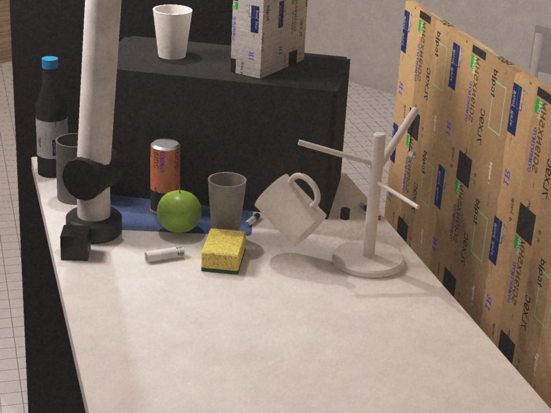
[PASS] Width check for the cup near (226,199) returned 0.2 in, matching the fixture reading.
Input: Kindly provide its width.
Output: About 0.2 feet, going by the photo. Is 0.2 in a typo?
